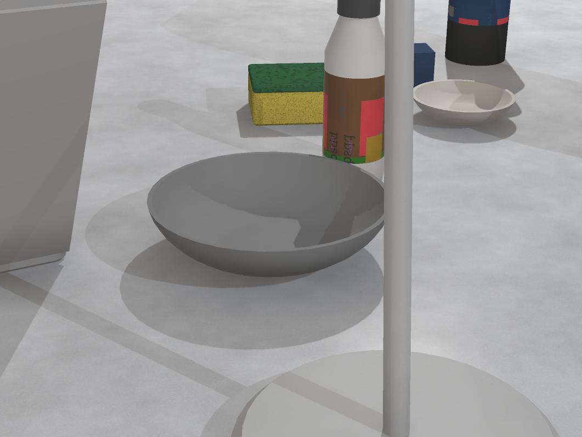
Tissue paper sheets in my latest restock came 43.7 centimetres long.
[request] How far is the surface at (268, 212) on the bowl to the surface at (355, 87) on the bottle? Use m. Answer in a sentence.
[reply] The distance is about 0.11 meters.
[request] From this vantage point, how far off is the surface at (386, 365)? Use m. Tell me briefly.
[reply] Maybe 0.453 meters.
